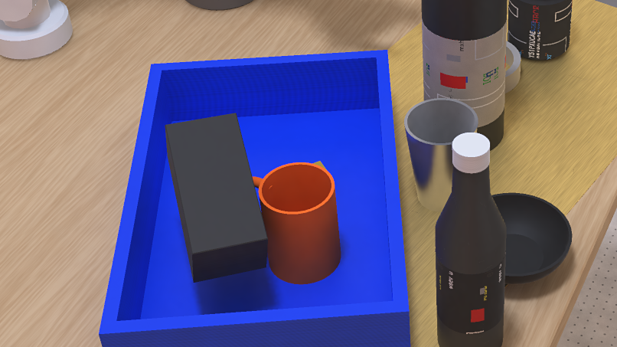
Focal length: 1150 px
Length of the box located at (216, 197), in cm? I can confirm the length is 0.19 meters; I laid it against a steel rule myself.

19

